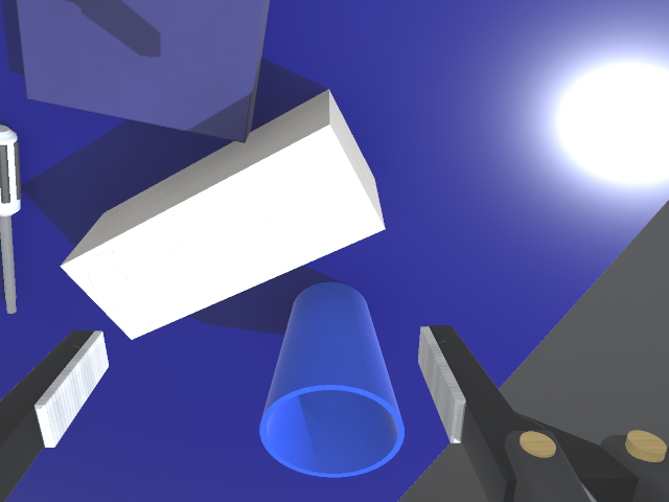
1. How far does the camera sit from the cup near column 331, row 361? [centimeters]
21.3cm
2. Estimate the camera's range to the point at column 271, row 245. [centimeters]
20.3cm
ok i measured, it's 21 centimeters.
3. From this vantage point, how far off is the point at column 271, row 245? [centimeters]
21cm
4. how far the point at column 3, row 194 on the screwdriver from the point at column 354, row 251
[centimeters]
18.8cm
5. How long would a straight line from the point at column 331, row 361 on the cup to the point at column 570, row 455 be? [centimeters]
15.2cm
